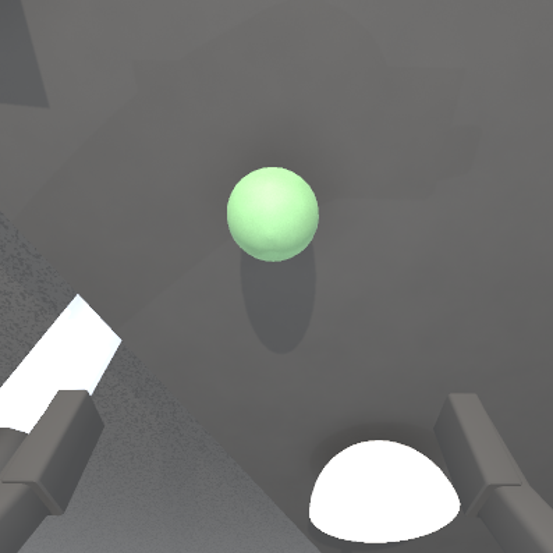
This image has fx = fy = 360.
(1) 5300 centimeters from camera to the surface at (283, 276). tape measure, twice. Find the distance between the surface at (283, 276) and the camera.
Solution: I think there's been a mix-up: it looks like 28.8 centimeters, not 5300 centimeters.
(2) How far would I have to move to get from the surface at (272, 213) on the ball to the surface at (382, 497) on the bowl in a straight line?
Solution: 41.5 centimeters
